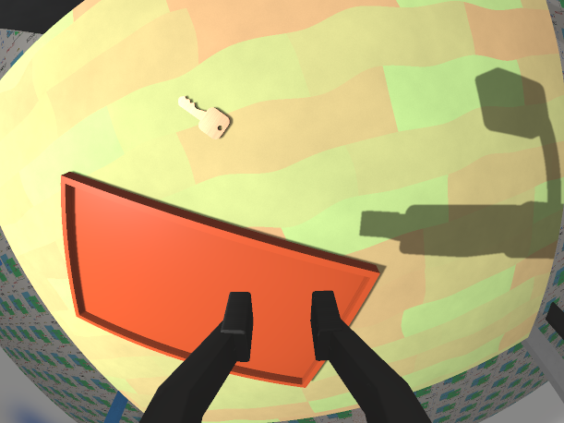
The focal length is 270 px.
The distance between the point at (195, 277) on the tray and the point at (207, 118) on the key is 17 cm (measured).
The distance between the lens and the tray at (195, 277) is 28.8 cm.
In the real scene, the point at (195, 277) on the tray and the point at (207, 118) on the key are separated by 17 cm, point to point.
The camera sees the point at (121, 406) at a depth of 142.4 cm.
